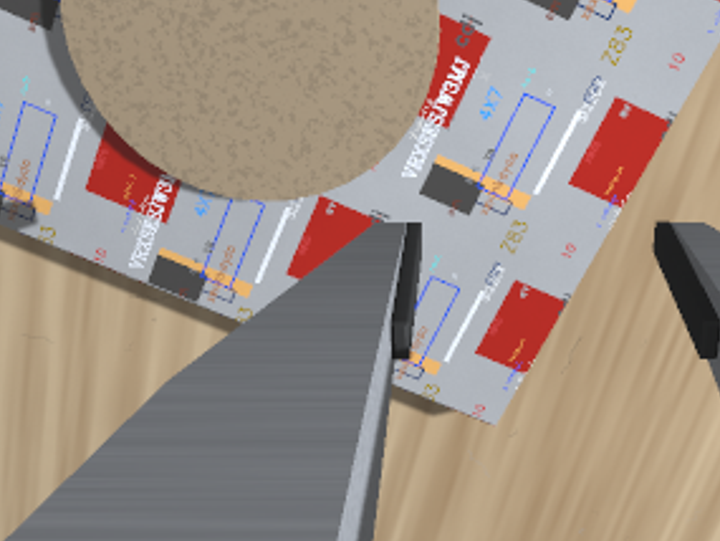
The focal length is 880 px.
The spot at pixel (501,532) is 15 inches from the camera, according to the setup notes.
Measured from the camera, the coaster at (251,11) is 11 inches away.
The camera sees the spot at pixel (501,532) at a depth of 15 inches.
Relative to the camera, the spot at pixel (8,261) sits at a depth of 14 inches.
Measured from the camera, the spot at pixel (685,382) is 13 inches away.
